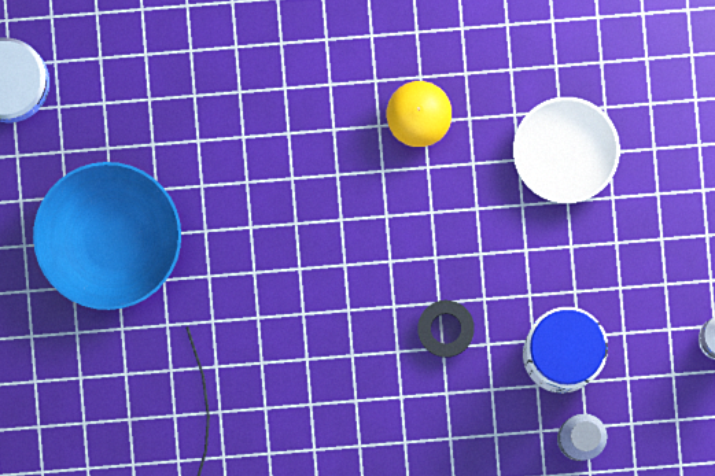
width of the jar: 0.09 metres
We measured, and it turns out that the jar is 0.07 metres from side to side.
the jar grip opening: 0.07 metres
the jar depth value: 1.99 metres
